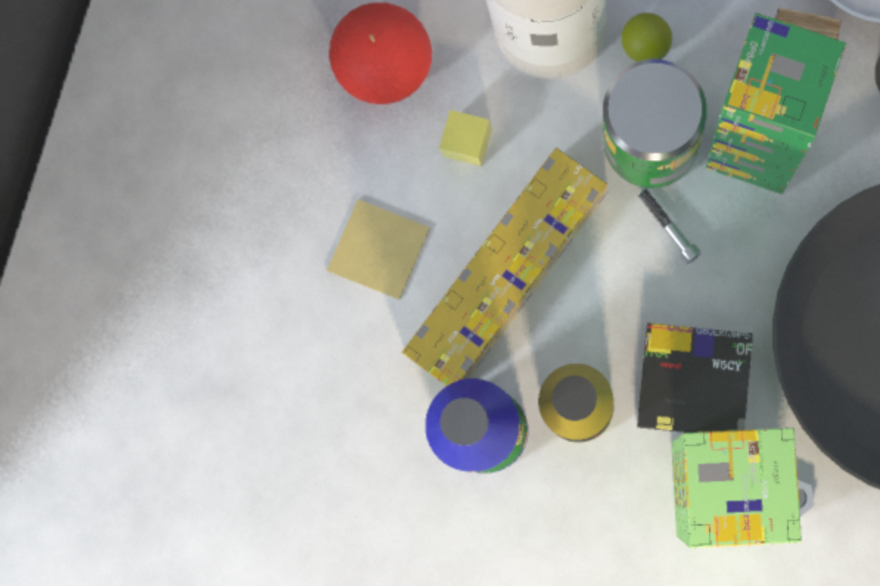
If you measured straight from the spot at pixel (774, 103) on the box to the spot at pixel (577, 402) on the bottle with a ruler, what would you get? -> Straight line: 238 mm.
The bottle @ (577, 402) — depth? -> The bottle @ (577, 402) sits about 1022 mm away.
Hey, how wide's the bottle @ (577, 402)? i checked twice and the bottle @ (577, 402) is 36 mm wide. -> 36 mm
